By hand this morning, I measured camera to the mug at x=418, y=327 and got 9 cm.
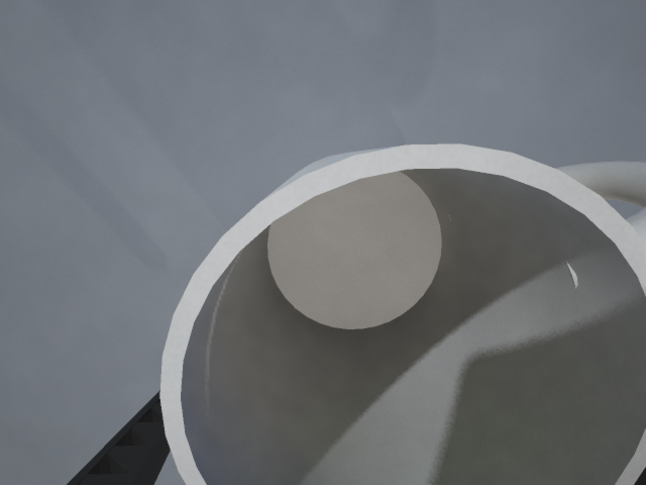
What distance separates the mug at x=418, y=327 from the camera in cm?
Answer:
9 cm
